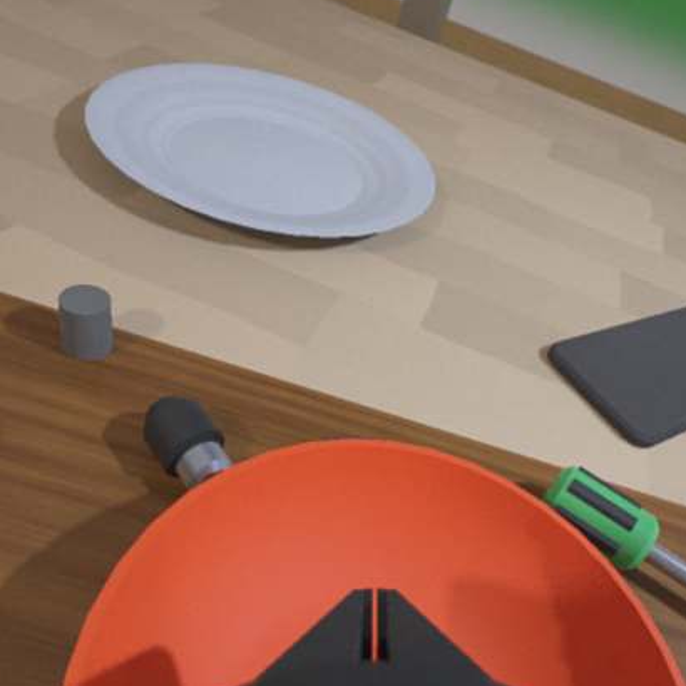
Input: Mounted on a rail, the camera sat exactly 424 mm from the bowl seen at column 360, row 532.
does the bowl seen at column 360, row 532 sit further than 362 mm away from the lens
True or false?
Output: True.
